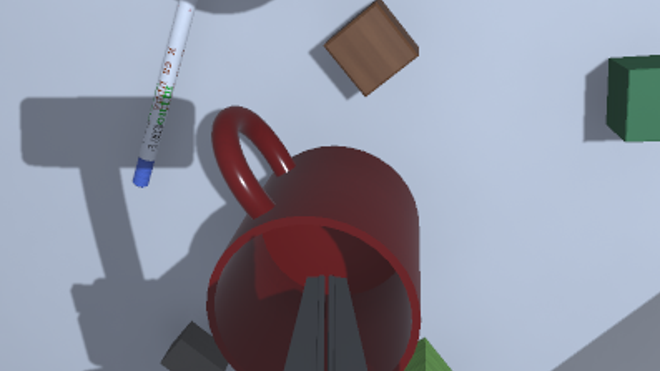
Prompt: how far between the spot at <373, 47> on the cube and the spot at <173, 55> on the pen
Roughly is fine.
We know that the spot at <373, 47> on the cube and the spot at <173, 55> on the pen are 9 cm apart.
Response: 9 cm

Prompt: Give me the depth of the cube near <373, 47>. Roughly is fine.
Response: approx. 26 cm

